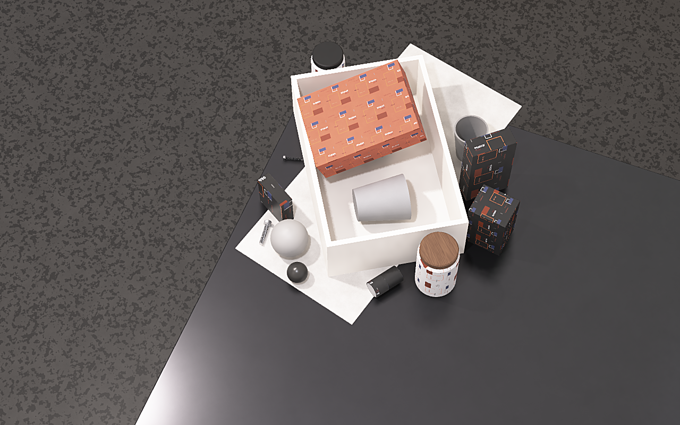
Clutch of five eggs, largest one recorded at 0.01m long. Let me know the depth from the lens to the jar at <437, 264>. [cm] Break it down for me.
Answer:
Actual size ≈ 7.4 cm
Edges: (416, 261), (457, 267)
Size in the image = √((457 − 416)² + (267 − 261)²) = 41 px
Focal length ≈ 1250 px
Depth = focal length × actual size / size in the image = 1250 × 7.4 / 41 = 225.6 cm
